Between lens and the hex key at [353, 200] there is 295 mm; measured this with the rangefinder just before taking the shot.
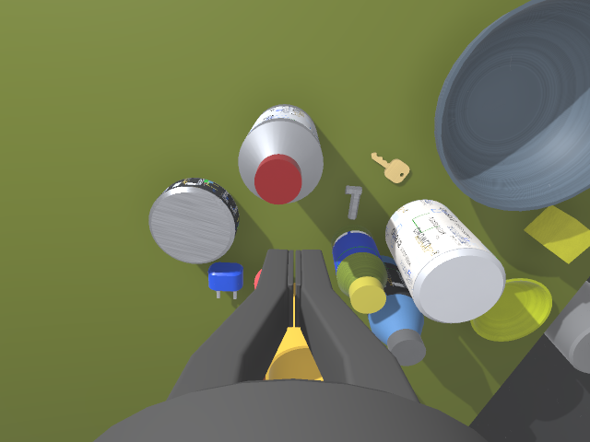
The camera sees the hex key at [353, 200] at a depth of 295 mm.
